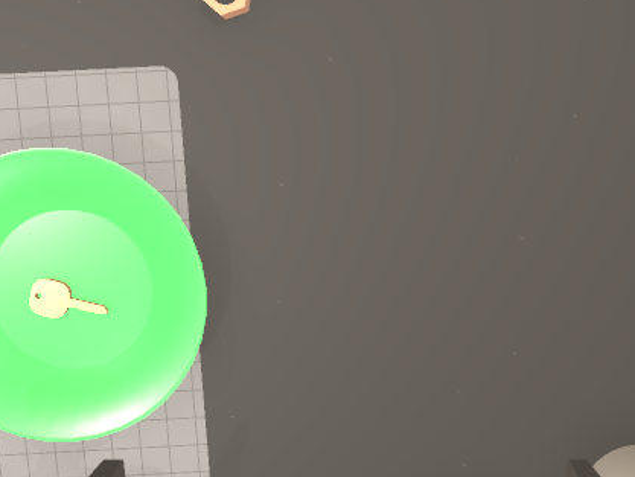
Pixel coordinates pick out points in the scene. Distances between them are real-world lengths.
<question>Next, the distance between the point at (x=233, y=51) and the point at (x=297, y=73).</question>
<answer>~1.6 inches</answer>
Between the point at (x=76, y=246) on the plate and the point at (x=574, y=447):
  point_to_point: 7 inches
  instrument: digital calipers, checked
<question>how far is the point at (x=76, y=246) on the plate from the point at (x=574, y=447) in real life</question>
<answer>7 inches</answer>
